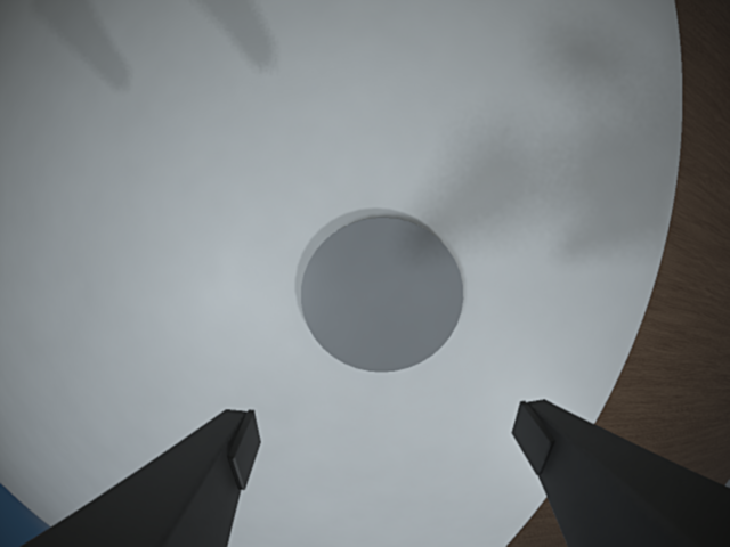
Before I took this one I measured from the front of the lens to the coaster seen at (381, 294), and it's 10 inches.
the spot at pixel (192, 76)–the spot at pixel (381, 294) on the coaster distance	9.6 inches.
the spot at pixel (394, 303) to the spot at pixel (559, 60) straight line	9.9 inches.
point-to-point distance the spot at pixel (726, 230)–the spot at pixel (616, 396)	55.5 inches.
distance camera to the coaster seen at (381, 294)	10 inches.
